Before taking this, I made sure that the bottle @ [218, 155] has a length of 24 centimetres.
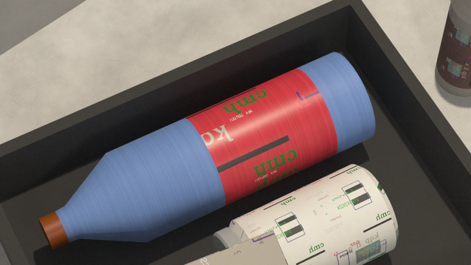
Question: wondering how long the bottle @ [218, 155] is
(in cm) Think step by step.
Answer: True size = 24.0 cm (given)
There's nothing to calculate: the length is 24.0 cm.
